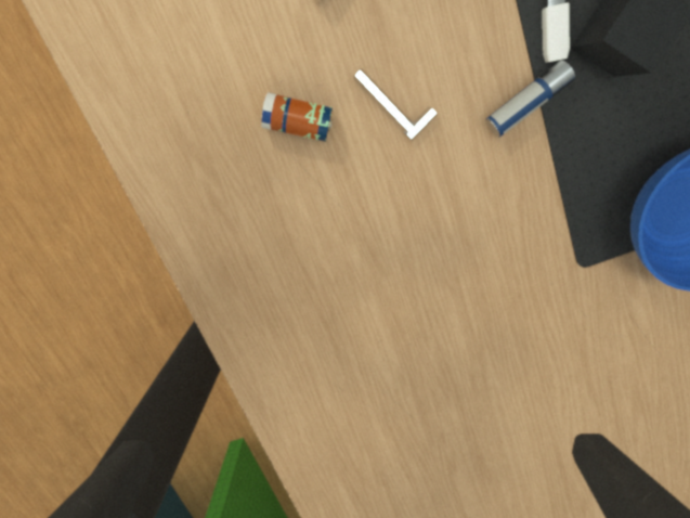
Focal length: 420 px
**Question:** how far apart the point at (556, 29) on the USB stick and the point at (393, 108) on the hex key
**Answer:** approximately 12.7 cm

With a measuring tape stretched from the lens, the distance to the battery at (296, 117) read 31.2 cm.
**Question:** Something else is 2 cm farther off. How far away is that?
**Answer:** 33.2 cm

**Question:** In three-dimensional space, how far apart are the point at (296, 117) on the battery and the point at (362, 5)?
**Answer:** approximately 9.4 cm

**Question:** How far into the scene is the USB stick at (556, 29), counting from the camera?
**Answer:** approximately 30.6 cm

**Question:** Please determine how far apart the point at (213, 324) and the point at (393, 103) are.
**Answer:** approximately 25.3 cm

